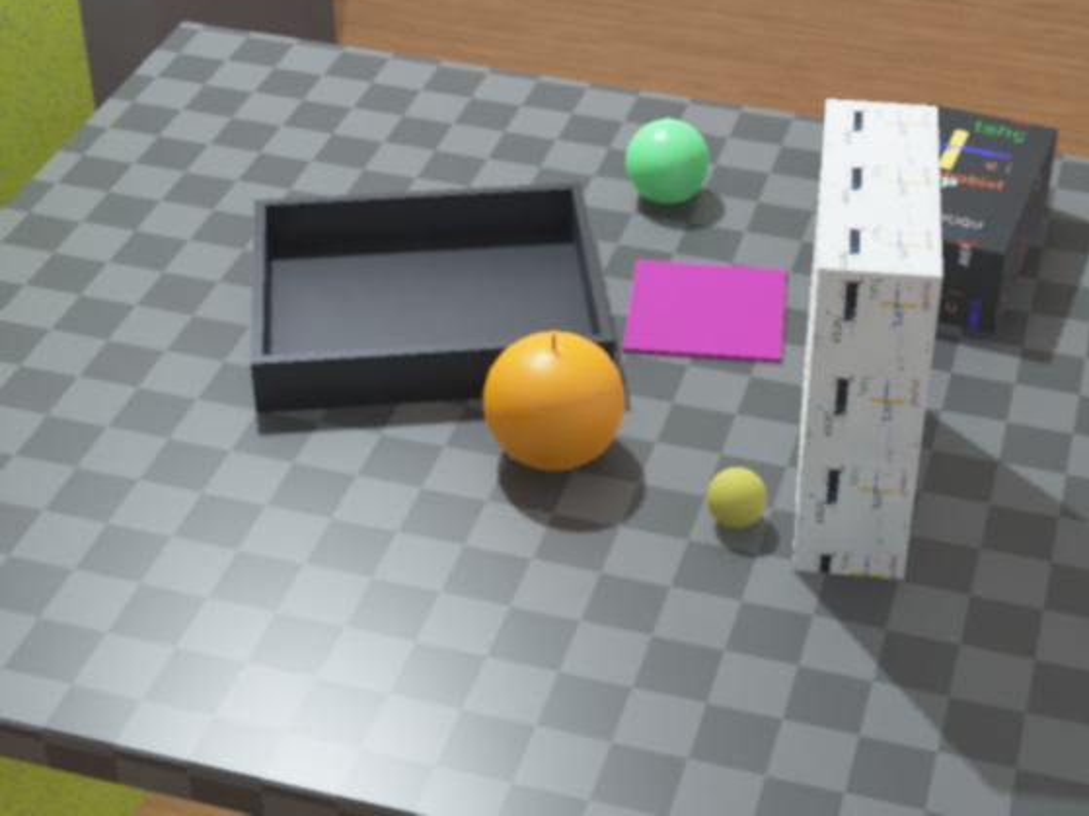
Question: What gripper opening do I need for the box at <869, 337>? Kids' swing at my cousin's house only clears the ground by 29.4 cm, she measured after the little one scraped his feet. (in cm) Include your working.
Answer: Distance from the camera ≈ 104.9 cm
Endpoints: (809, 334), (932, 344)
Size in the image = sqrt((932 - 809)^2 + (344 - 334)^2) = 123 px
Focal length ≈ 2100 px
Actual size = distance from the camera * size in the image / focal length = 104.9 * 123 / 2100 = 6.1 cm
